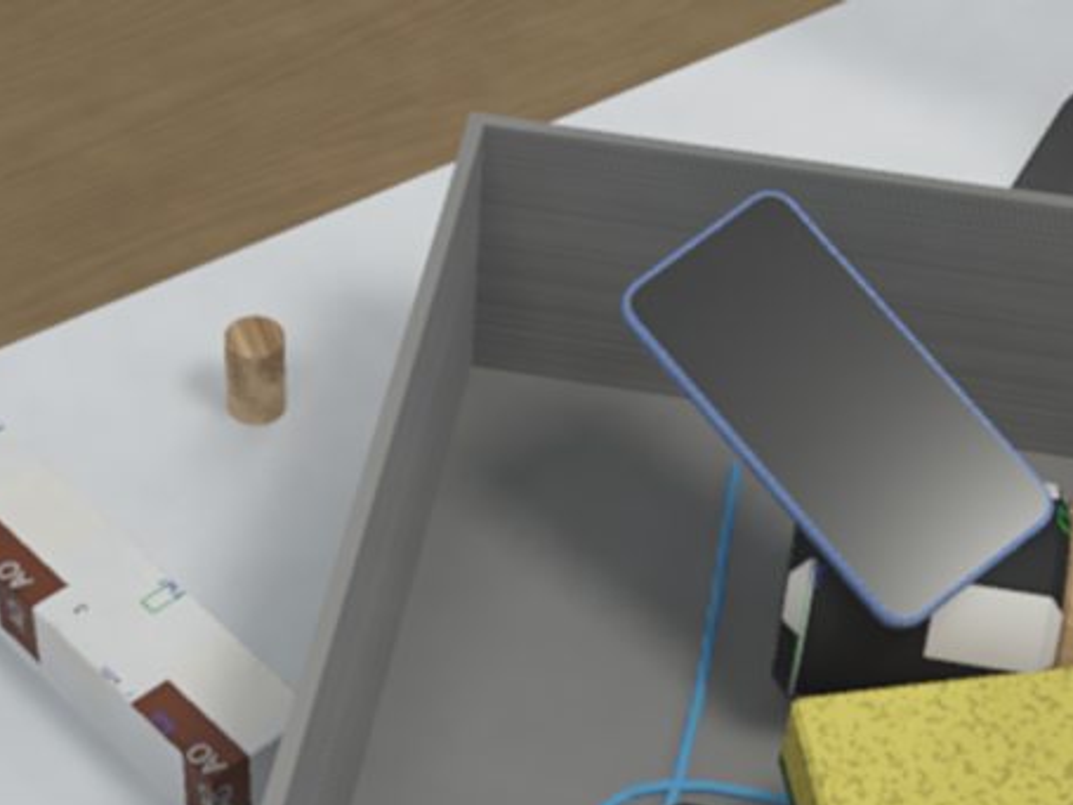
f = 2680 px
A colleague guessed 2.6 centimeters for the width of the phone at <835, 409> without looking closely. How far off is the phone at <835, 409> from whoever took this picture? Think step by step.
True span ≈ 7.0 cm
Endpoints: (755, 476), (914, 339)
Span in the image = √((914 - 755)² + (476 - 339)²) = 210 px
Distance from the camera = focal length × true span / span in the image = 2680 × 7.0 / 210 = 89.3 cm
